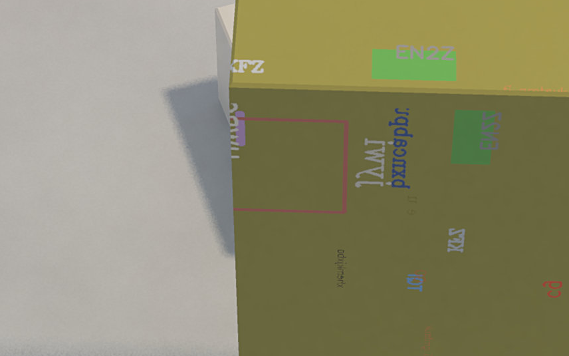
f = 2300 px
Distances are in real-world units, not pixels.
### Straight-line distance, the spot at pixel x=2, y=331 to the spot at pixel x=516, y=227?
Roughly 21.9 cm in a straight line.

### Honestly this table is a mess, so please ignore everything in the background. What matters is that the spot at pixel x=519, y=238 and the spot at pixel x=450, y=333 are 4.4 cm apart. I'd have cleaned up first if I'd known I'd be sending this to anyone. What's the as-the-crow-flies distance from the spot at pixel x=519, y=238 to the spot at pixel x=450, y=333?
I get 4.4 cm.

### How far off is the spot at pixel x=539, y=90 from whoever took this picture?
53 cm from the camera.

